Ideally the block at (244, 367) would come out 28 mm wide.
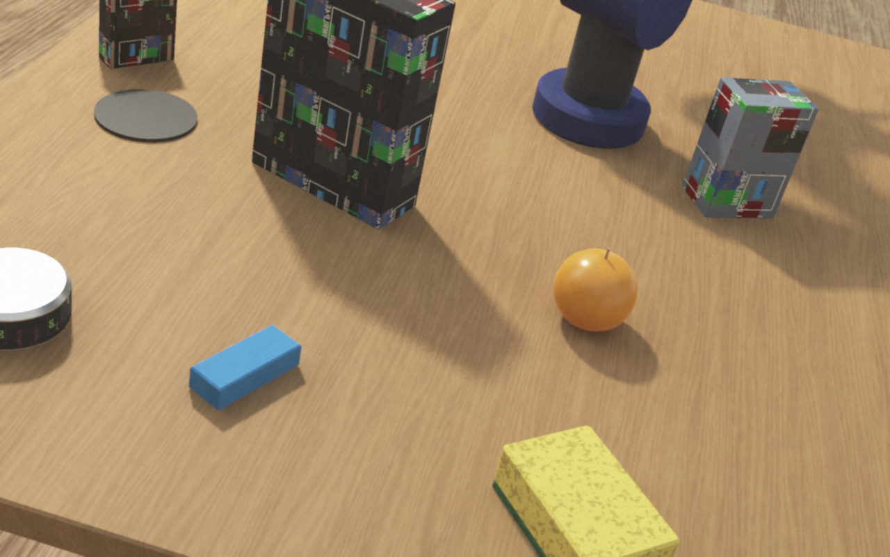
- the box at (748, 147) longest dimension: 142 mm
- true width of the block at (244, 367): 36 mm
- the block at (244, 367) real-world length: 81 mm
